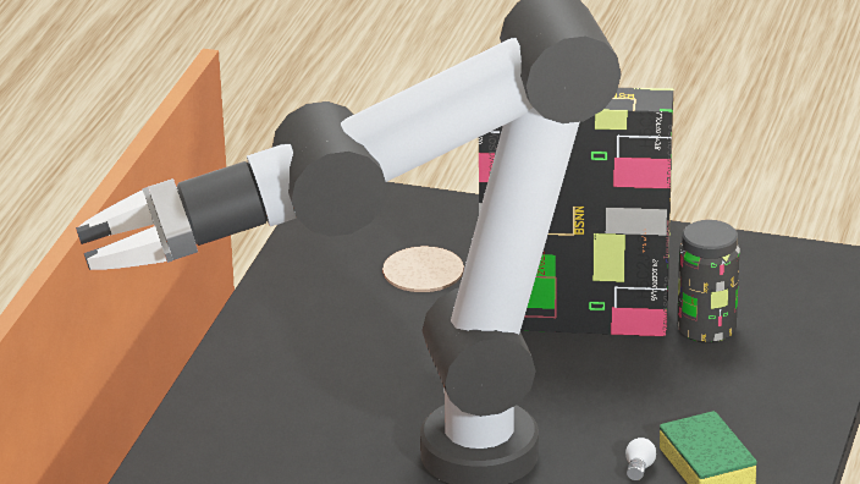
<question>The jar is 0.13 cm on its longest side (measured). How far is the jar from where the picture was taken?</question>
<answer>3.23 m</answer>
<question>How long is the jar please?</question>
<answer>That 0.13 cm doesn't fit this picture. I'd estimate 0.13 m.</answer>
